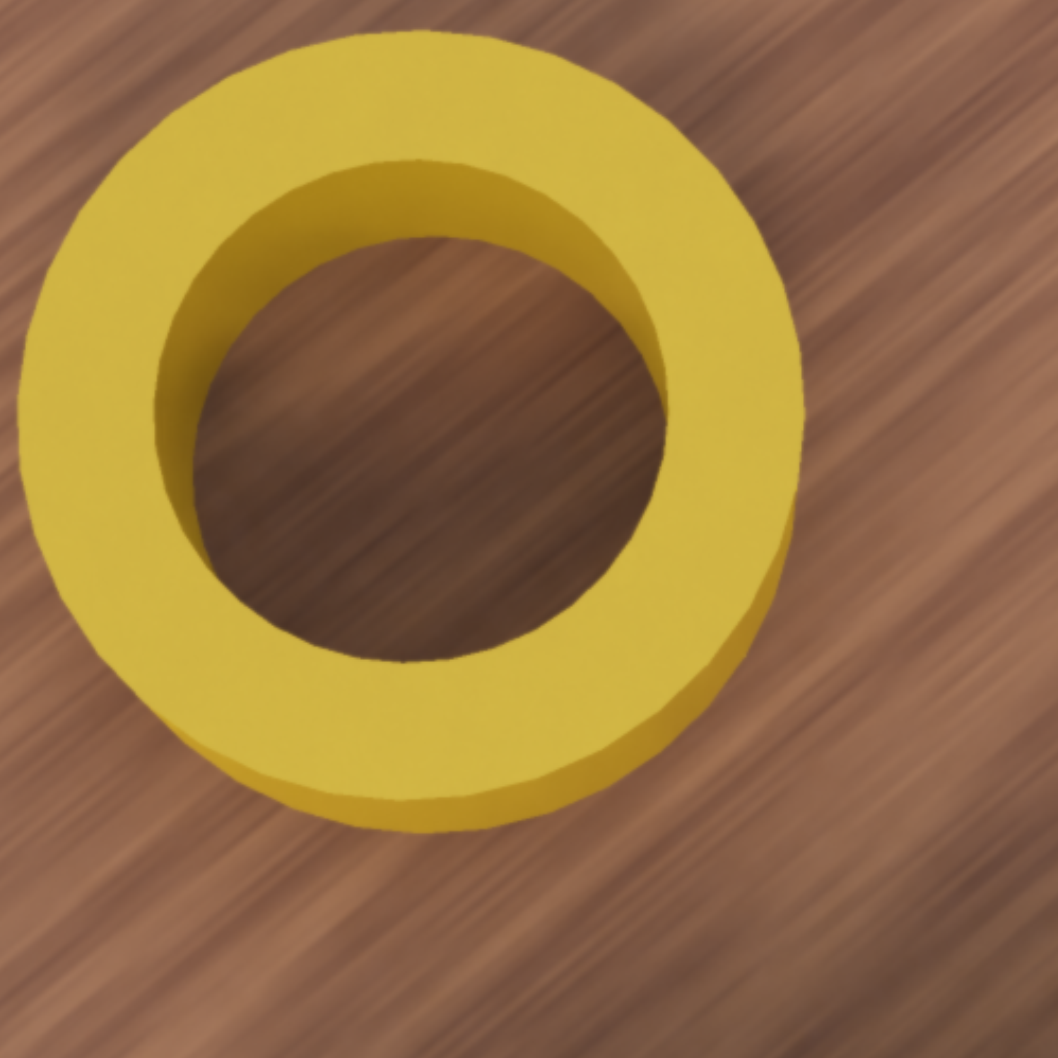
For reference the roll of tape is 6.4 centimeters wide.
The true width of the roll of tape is 6.4 centimeters.
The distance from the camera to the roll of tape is 32.4 centimeters.
